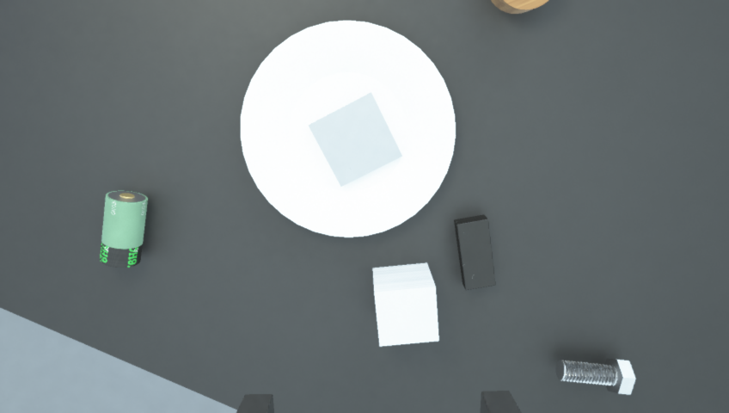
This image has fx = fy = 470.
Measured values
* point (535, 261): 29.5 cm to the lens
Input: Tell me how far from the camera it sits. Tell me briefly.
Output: No need to estimate: it's 29.5 cm.
